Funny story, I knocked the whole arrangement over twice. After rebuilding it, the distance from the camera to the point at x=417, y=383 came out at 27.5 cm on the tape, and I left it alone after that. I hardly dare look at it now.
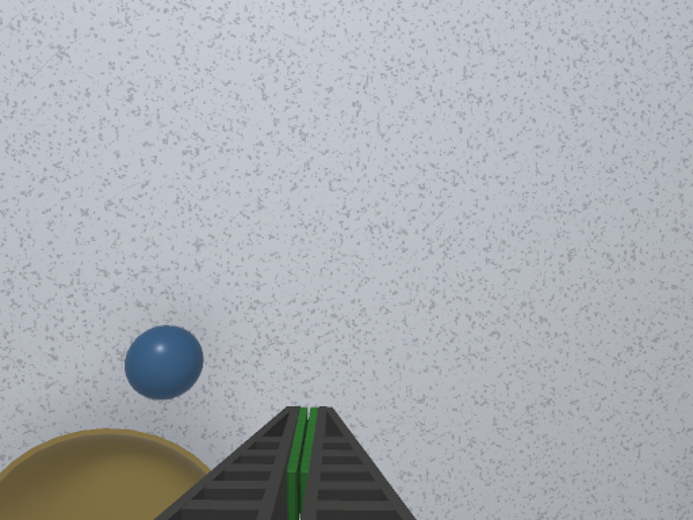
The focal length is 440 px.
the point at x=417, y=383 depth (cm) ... 27.5
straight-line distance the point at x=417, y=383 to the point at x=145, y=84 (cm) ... 23.8
